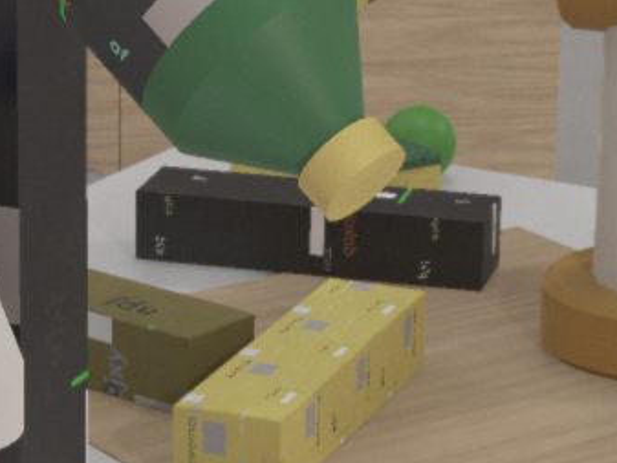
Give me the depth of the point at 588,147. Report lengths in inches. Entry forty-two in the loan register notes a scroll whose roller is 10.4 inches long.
197.6 inches
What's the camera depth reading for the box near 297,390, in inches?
51.4 inches
